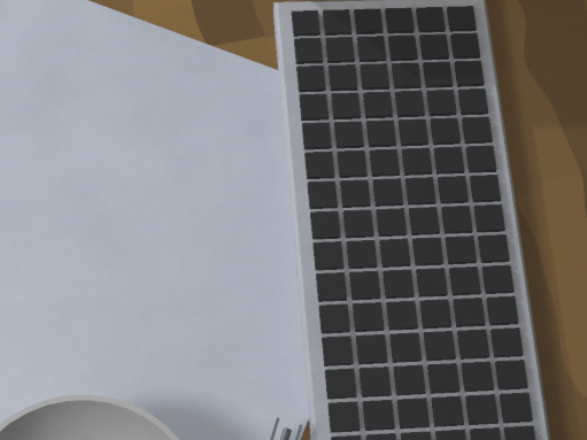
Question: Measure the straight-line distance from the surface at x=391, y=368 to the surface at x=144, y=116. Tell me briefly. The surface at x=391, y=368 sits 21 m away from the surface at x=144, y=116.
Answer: I think there's been a mix-up: it looks like 21.1 cm, not 21 m.

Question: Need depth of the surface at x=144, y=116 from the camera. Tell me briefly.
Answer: I'd say 97.2 cm.

